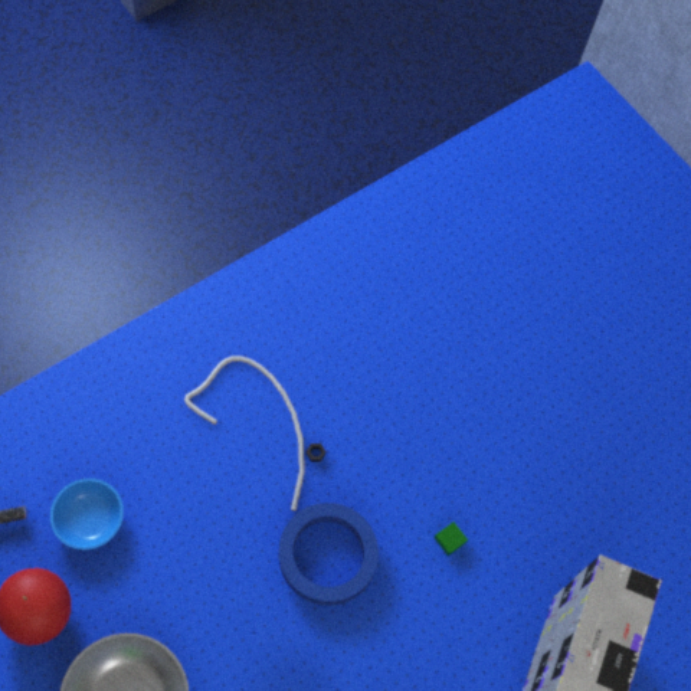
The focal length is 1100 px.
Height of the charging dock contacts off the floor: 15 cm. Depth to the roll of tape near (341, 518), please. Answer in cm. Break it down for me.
Physical span ≈ 10.4 cm
Endpoints: (279, 554), (377, 554)
Span in pixels = 377 - 279 = 98 px
Depth = focal length * physical span / span in pixels = 1100 * 10.4 / 98 = 116.7 cm
